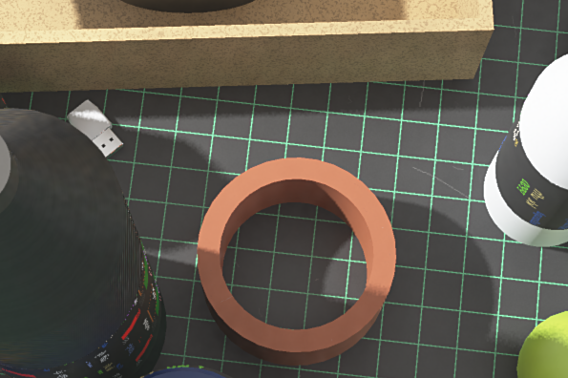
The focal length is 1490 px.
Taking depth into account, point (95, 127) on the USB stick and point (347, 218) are 14.2 cm apart.
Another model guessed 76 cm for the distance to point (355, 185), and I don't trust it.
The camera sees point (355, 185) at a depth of 74 cm.
